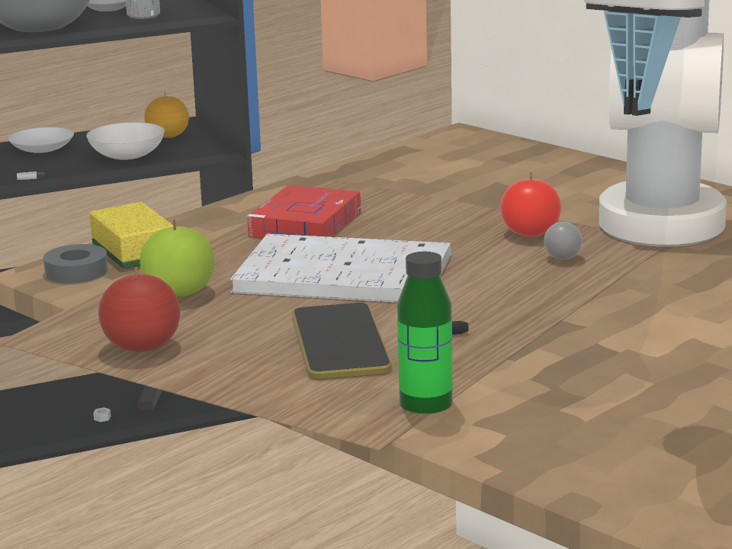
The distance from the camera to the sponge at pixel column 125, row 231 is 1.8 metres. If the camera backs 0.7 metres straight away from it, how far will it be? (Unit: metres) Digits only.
2.5

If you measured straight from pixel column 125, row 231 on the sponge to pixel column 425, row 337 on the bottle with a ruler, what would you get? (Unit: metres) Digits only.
0.49

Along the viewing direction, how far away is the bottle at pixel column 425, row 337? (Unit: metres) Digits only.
1.43

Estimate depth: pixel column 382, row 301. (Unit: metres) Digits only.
1.69

